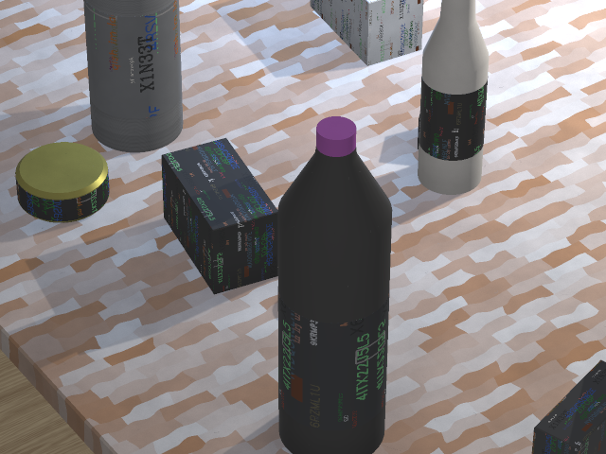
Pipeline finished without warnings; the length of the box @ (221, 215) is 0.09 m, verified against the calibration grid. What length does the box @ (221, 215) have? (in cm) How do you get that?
Real size ≈ 9.0 cm (given)
There's nothing to calculate: the length is 9.0 cm.
